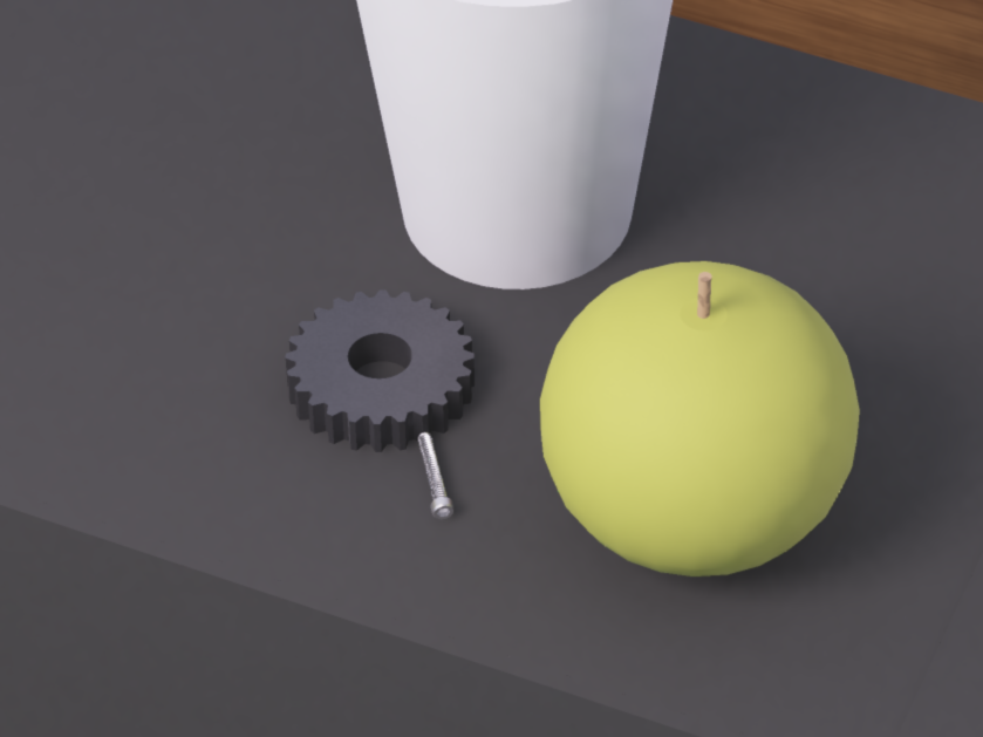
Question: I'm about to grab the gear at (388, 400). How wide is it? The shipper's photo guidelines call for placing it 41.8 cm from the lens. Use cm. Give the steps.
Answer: Depth ≈ 75.5 cm
Opposite edges: (286, 370), (473, 370)
Span in the image = 473 - 286 = 187 px
Focal length ≈ 3610 px
Real span = depth × span in the image / focal length = 75.5 × 187 / 3610 = 3.9 cm
